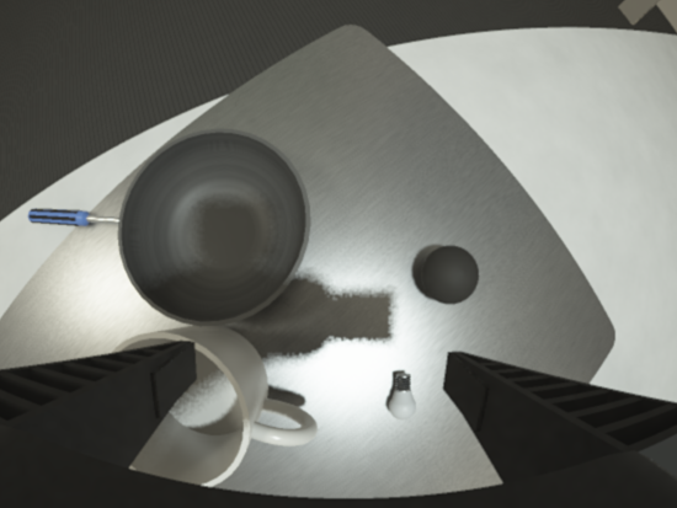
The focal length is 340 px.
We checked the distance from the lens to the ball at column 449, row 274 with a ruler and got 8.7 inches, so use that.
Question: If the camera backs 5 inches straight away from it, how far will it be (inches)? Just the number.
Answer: 13.7

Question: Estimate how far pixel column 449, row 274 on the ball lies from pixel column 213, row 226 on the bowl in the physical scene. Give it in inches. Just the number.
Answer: 6.8

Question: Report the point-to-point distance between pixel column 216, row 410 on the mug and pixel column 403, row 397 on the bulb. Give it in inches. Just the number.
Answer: 5.4

